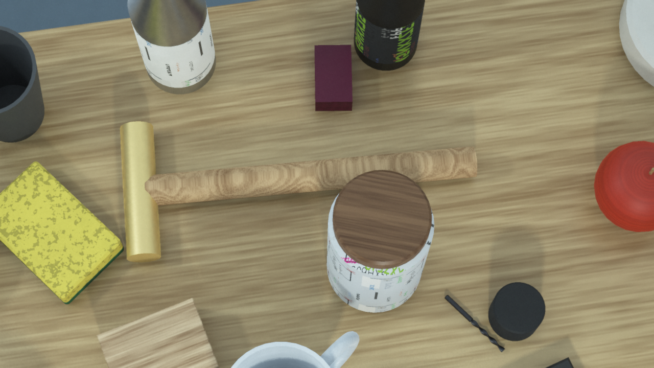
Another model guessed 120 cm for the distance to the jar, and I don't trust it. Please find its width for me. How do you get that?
Distance from the camera ~ 94.6 cm
Endpoints: (328, 226), (427, 255)
Size in pixels = sqrt((427 - 328)**2 + (255 - 226)**2) = 103 px
Focal length ~ 1340 px
Physical size = distance from the camera * size in pixels / focal length = 94.6 * 103 / 1340 = 7.3 cm
